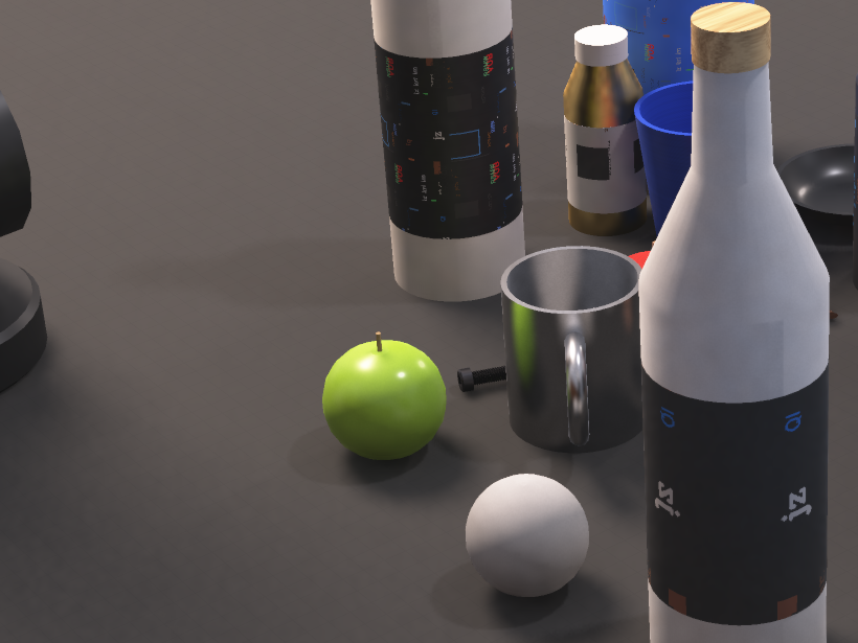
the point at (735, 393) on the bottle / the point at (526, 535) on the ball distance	15.5 cm
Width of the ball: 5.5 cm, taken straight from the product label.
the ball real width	5.5 cm
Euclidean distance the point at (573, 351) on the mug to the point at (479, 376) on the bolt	11.7 cm
